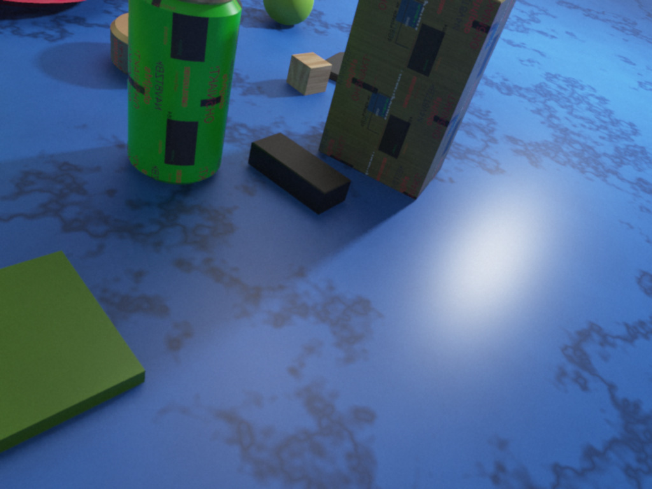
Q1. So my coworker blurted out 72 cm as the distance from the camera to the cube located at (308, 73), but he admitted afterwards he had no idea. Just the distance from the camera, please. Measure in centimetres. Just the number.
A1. 52

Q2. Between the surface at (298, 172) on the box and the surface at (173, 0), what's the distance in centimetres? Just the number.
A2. 14

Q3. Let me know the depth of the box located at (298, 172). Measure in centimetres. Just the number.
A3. 39.2

